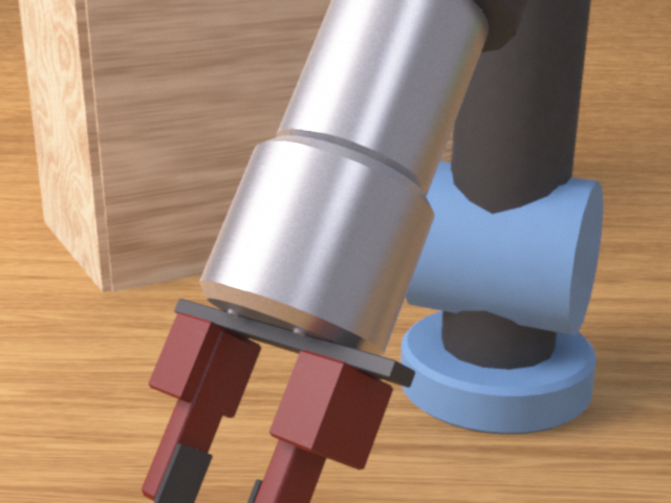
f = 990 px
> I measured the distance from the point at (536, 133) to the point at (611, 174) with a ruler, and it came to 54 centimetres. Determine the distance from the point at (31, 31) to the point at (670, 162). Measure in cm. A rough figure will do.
68 centimetres
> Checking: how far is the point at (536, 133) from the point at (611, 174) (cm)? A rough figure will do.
54 centimetres
